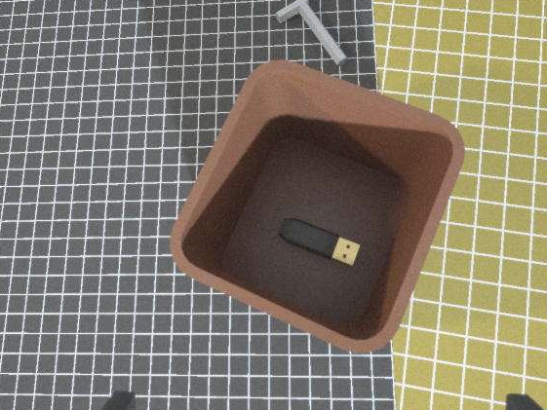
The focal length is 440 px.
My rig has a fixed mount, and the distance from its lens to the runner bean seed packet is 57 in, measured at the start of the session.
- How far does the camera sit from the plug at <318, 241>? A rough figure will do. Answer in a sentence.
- The range from the camera to the plug at <318, 241> is 9 in.
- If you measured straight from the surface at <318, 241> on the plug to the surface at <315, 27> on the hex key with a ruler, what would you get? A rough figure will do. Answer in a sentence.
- From the surface at <318, 241> on the plug to the surface at <315, 27> on the hex key it is 5 in.
